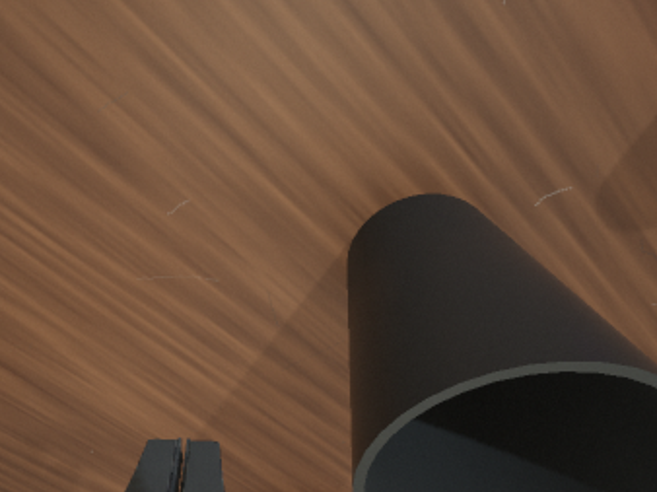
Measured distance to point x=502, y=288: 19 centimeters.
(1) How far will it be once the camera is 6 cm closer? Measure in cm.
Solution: 13 cm
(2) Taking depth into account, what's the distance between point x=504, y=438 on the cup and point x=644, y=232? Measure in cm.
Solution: 13.5 cm
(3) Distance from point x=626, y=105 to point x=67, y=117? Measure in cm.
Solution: 25.2 cm
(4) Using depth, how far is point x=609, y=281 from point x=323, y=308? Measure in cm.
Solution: 15.3 cm
